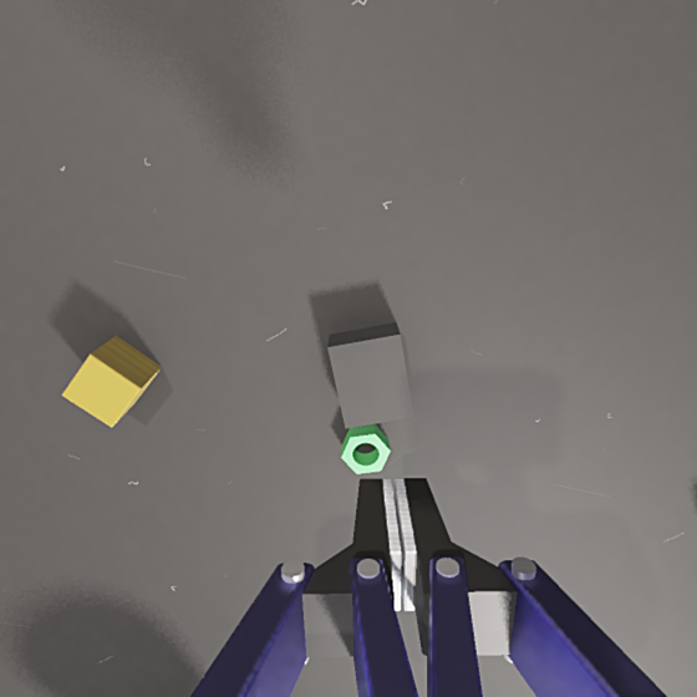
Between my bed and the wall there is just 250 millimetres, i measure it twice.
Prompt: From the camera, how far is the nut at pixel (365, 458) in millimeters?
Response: 223 millimetres.

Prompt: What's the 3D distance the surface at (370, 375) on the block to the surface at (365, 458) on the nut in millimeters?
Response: 49 millimetres.

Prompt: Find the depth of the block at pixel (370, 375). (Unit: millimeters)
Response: 195 millimetres.

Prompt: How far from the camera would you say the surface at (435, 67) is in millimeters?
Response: 171 millimetres.

